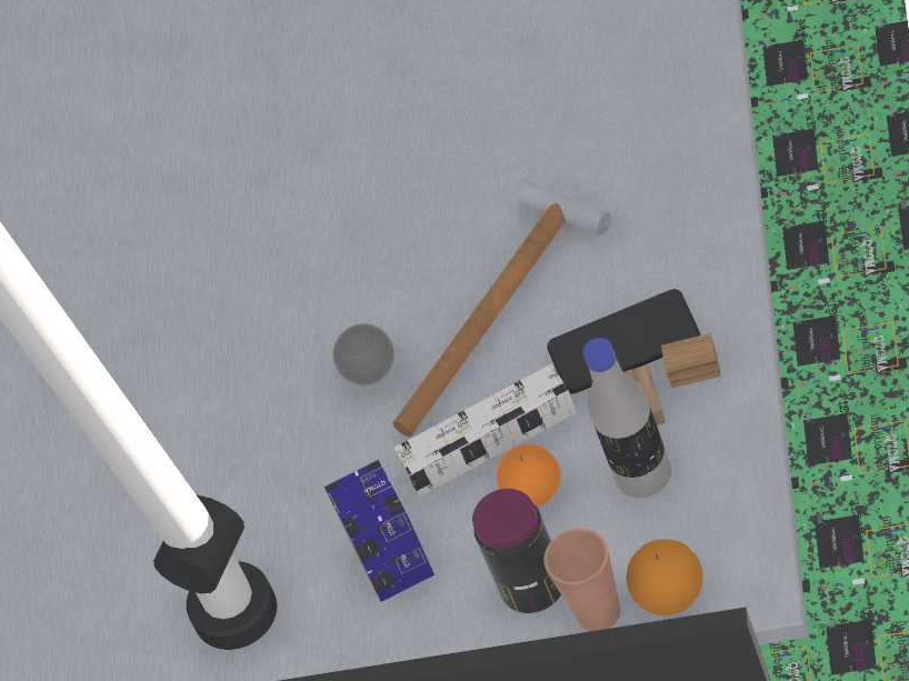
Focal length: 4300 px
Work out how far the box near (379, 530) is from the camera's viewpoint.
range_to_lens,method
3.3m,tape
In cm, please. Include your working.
Depth = 330.0 cm (as stated)
There's nothing to calculate: the depth is 330.0 cm.
